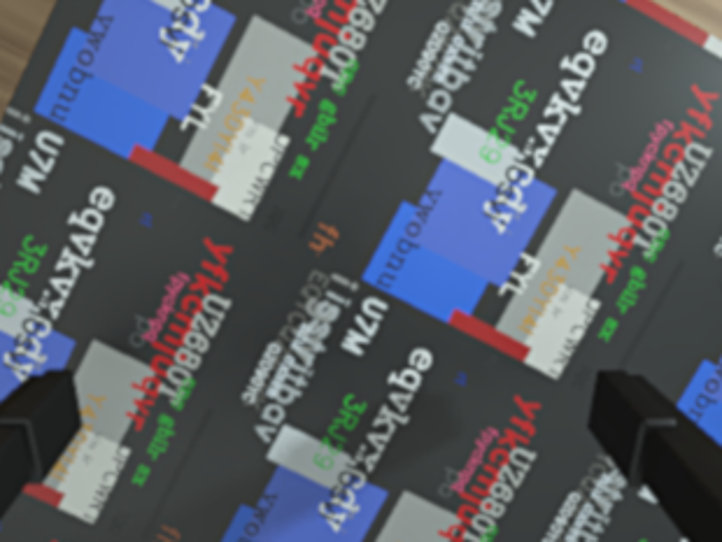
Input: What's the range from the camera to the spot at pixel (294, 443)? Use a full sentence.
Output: In camera coordinates, the spot at pixel (294, 443) has a depth of 13 cm.
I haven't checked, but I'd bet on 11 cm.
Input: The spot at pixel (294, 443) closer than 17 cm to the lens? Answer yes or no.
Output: Yes.
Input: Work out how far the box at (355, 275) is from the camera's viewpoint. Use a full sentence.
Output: The distance between the lens and the box at (355, 275) is 12.4 cm.
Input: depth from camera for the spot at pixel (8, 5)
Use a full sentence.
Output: The spot at pixel (8, 5) is at a depth of 16.2 cm.
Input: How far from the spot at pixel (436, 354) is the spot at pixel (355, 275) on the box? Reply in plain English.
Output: Straight-line distance, the spot at pixel (355, 275) on the box to the spot at pixel (436, 354): 2.9 cm.
